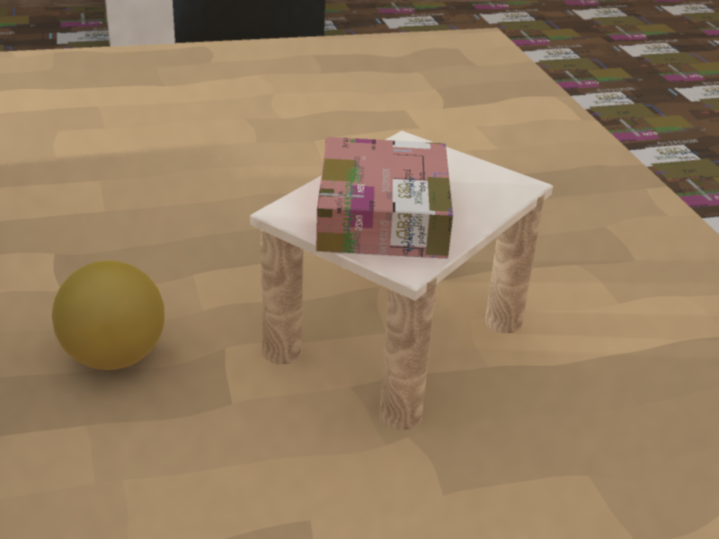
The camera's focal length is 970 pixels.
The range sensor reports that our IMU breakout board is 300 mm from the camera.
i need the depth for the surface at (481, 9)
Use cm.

307.9 cm

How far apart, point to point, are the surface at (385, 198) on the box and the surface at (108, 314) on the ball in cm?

17.5 cm

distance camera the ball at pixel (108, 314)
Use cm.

55.9 cm

